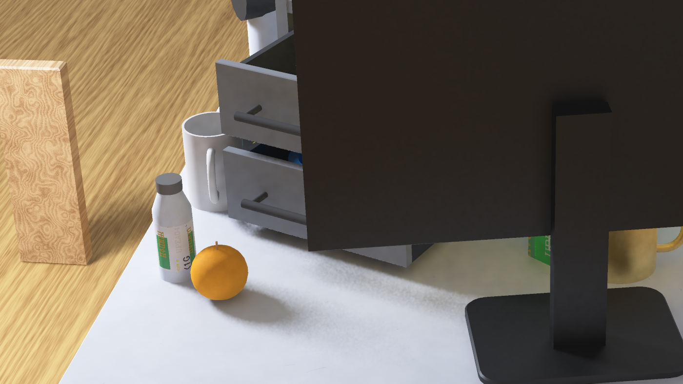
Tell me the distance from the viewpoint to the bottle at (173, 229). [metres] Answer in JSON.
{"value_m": 1.92}
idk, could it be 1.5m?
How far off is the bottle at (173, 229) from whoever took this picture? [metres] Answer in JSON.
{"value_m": 1.92}
